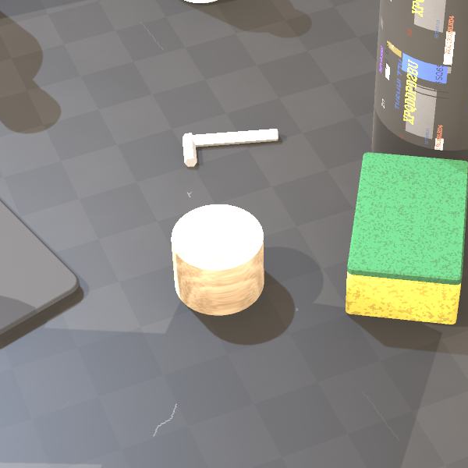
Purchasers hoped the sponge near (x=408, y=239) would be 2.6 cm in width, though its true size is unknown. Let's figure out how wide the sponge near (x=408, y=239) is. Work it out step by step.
Depth ≈ 81.2 cm
Endpoints: (352, 231), (463, 243)
Size in pixels = √((463 − 352)² + (243 − 231)²) = 112 px
Focal length ≈ 1430 px
Actual size = depth × size in pixels ÷ focal length = 81.2 × 112 ÷ 1430 = 6.4 cm
